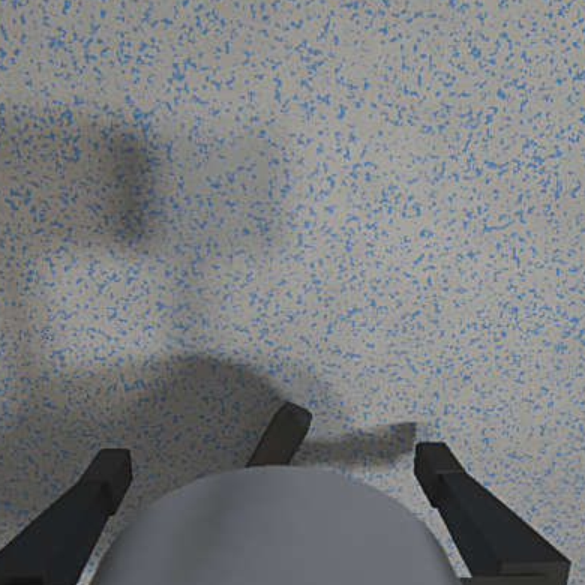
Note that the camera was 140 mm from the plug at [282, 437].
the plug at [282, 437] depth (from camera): 140 mm
